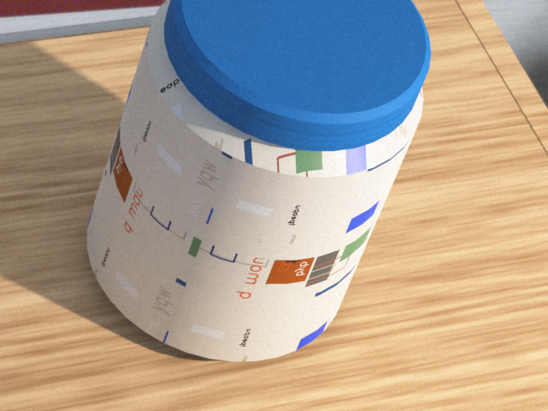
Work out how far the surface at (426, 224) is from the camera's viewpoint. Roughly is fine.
87 cm
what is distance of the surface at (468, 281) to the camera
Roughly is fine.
86 cm
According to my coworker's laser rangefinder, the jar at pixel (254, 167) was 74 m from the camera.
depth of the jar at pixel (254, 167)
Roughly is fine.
That 74 m doesn't fit this picture. I'd estimate 74 cm.
